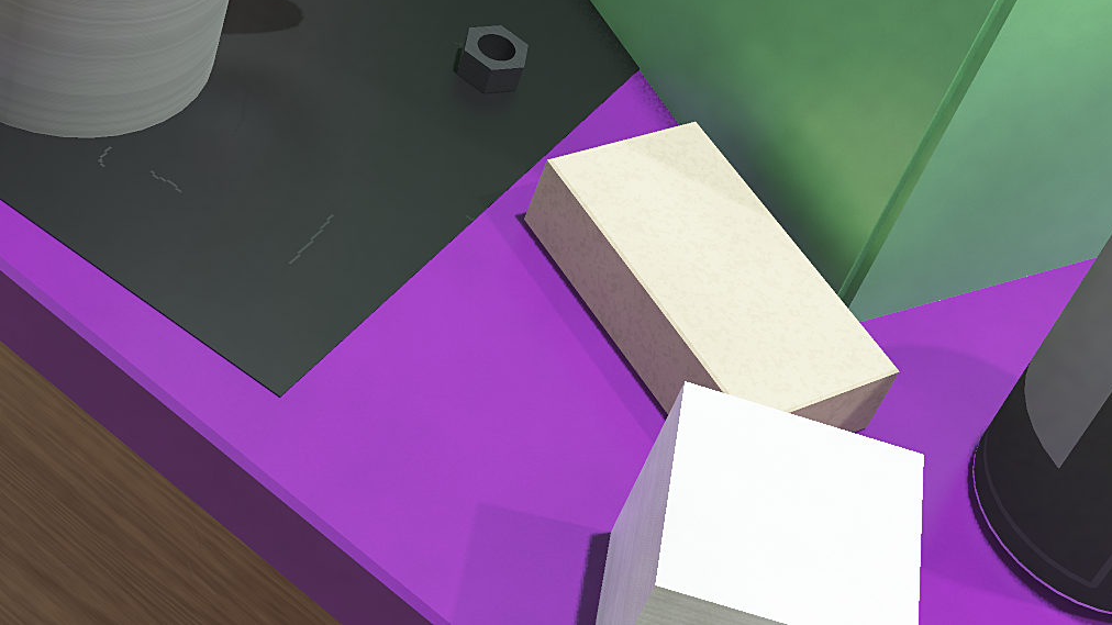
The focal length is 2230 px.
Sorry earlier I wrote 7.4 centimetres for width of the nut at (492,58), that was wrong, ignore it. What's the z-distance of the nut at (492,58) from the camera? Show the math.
Physical size: about 1.9 cm
Opposite edges: (463, 49), (522, 69)
Size in the image = sqrt((522 - 463)^2 + (69 - 49)^2) = 62 px
Depth = focal length * physical size / size in the image = 2230 * 1.9 / 62 = 68.3 cm
